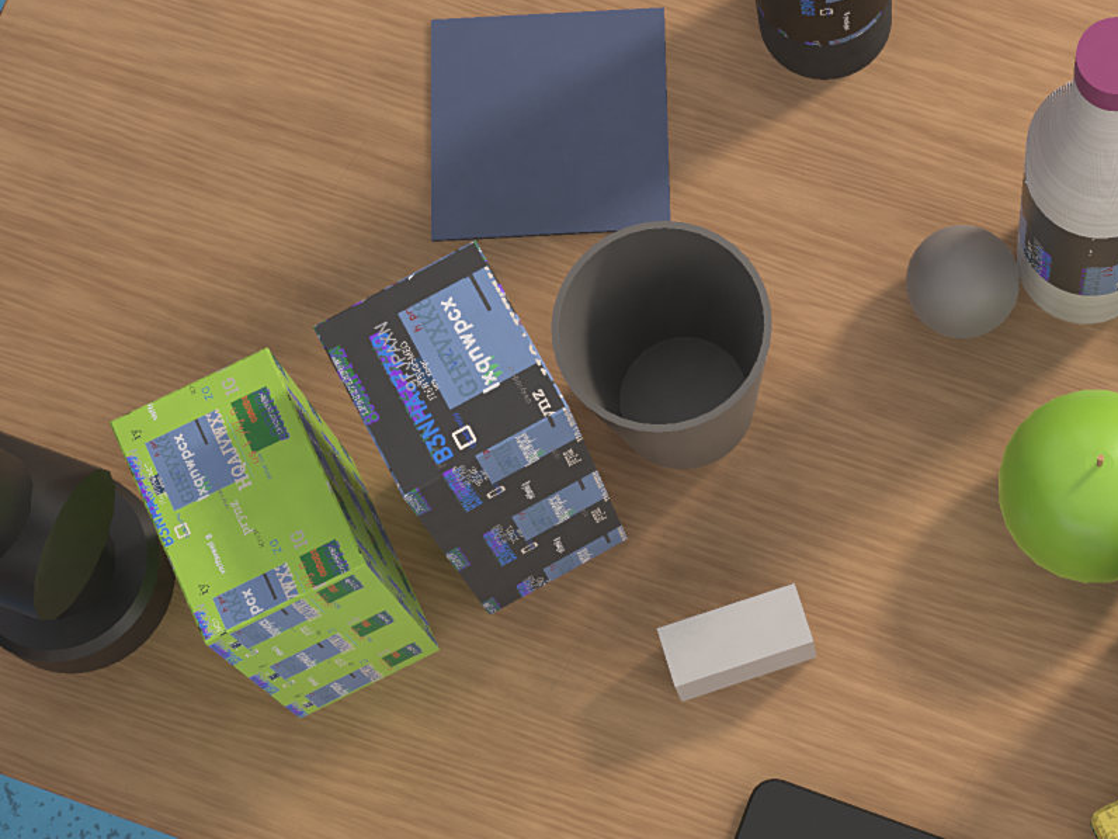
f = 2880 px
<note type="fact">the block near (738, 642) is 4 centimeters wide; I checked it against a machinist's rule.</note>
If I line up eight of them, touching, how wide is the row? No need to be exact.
It works out to 32 centimeters.
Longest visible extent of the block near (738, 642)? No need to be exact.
7 centimeters.
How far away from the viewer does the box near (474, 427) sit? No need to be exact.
The camera is 131 centimeters from the box near (474, 427).
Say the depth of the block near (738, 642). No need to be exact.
150 centimeters.
